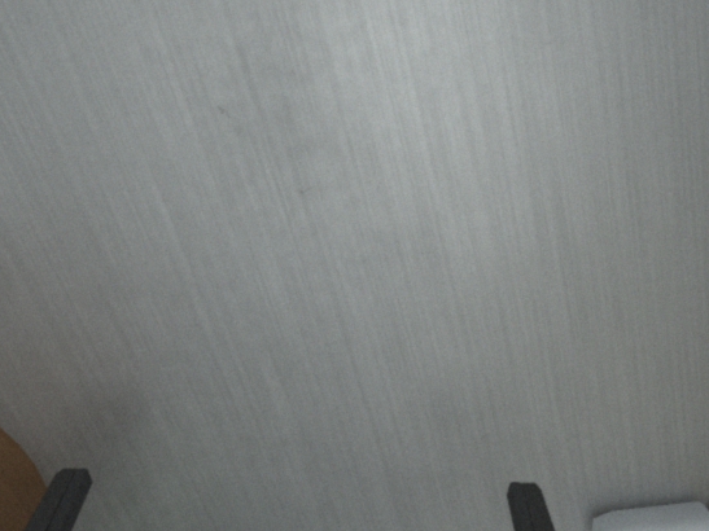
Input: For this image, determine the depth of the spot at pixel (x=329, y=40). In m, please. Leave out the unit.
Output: 0.125
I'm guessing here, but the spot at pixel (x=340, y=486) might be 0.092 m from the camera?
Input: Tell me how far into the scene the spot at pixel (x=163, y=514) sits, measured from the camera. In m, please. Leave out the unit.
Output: 0.164
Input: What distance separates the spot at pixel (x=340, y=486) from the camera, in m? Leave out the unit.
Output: 0.165
